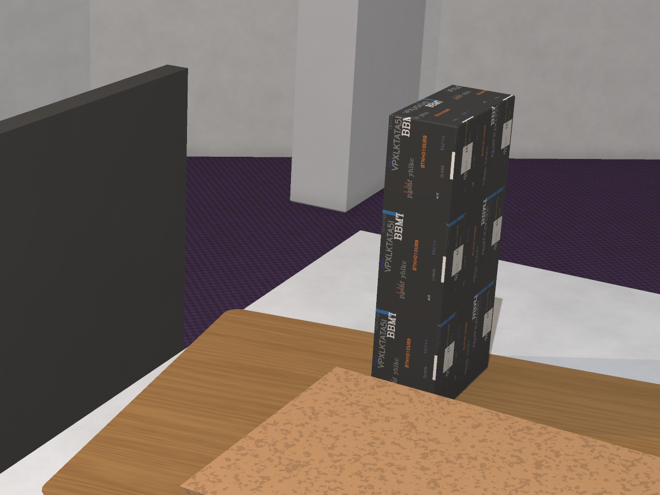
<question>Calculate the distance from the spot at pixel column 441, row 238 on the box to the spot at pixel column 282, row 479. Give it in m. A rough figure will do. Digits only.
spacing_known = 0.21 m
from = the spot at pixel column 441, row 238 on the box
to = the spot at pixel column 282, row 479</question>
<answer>0.21</answer>
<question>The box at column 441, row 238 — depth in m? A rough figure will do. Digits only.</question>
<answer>0.83</answer>
